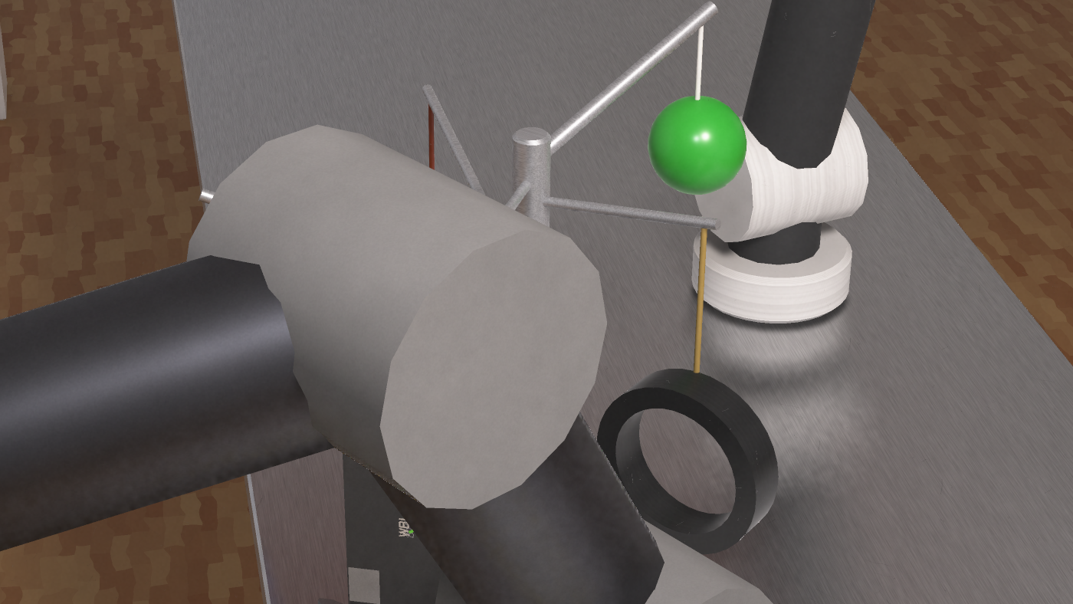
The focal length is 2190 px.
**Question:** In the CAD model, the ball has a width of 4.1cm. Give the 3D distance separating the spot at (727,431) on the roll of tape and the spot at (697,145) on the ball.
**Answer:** Straight line: 13cm.

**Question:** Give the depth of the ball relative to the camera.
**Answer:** That's 90.9cm.

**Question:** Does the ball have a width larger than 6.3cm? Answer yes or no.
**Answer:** No

